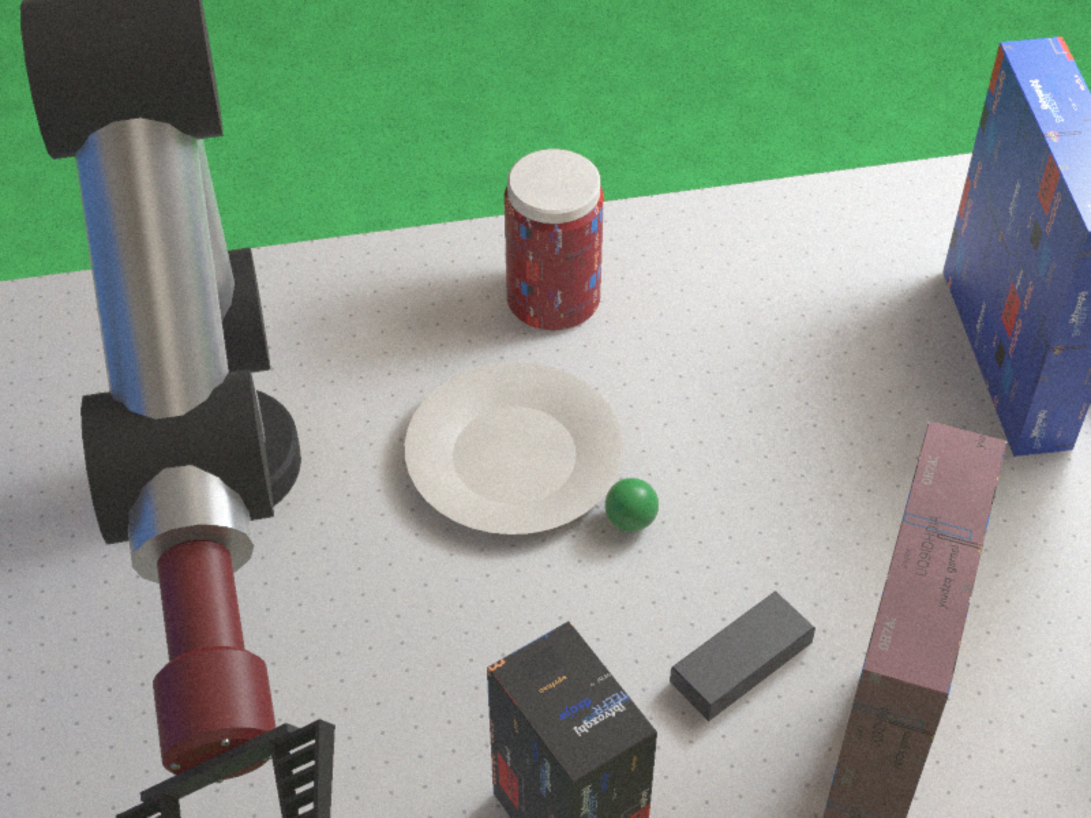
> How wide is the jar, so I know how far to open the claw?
81 mm
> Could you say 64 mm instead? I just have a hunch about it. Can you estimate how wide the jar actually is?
81 mm
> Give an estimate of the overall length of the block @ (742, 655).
110 mm
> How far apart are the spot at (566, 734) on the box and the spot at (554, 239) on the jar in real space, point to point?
489 mm
